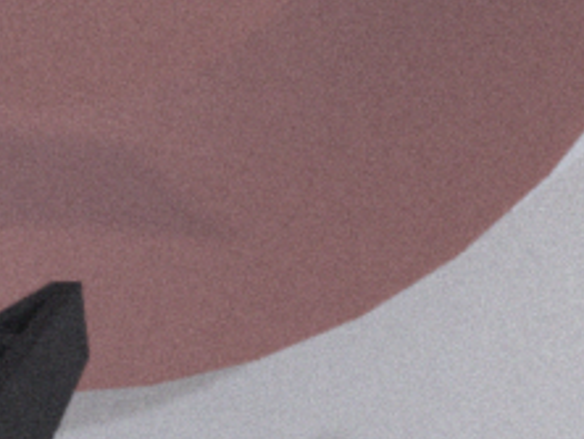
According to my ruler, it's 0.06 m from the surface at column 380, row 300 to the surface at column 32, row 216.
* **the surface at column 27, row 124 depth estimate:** 0.15 m
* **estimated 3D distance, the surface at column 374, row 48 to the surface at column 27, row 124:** 0.06 m
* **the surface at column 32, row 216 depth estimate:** 0.15 m
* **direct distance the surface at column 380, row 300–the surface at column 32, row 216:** 0.06 m
